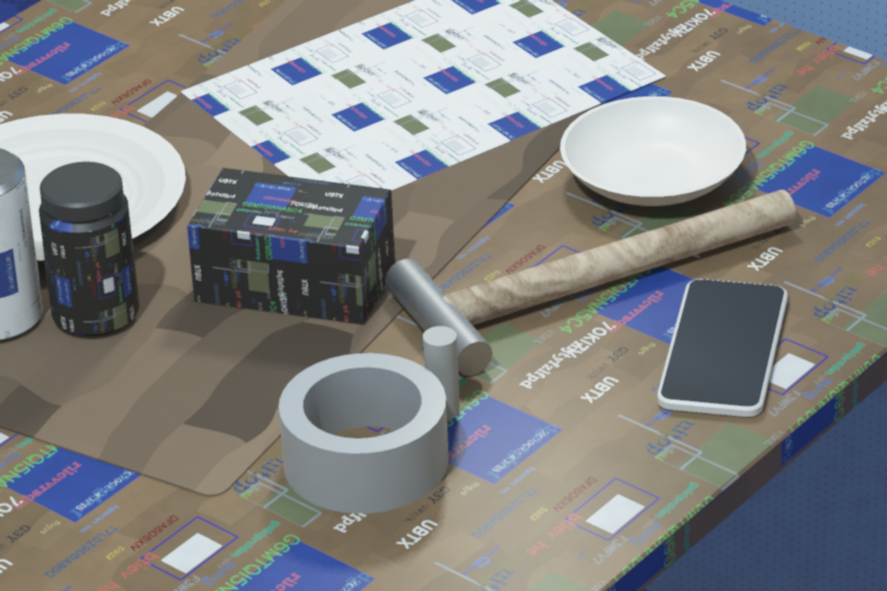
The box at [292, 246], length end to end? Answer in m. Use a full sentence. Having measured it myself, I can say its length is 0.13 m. The longest visible dimension of the box at [292, 246] is 0.13 m.
